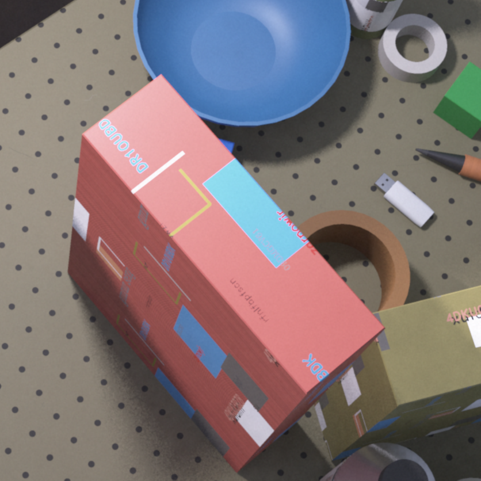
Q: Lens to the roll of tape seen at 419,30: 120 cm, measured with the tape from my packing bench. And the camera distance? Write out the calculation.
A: Distance: about 120.0 cm (as stated)
There's nothing to calculate: the depth is 120.0 cm.
